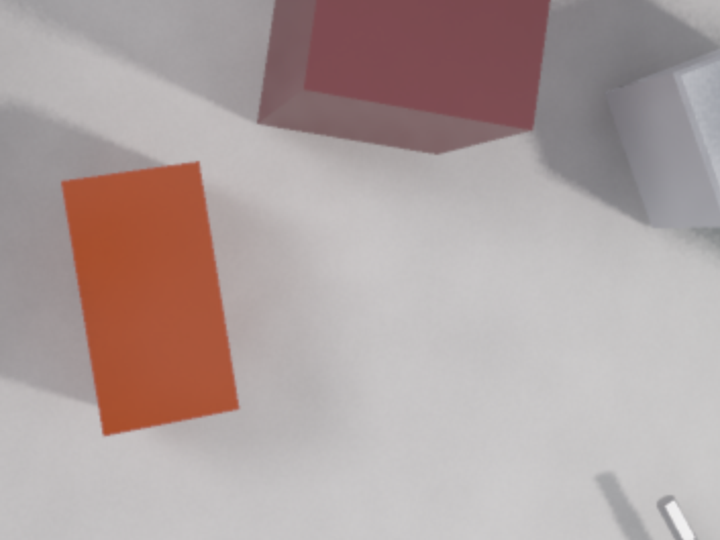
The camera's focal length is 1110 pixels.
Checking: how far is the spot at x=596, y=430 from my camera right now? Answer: 9.9 in.
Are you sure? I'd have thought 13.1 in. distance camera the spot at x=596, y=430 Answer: Around 9.9 in.
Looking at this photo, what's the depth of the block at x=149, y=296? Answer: I'd say 7.7 in.
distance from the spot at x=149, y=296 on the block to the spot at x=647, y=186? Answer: My estimate is 4.6 in.
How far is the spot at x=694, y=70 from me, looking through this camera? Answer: The camera is 8.6 in from the spot at x=694, y=70.
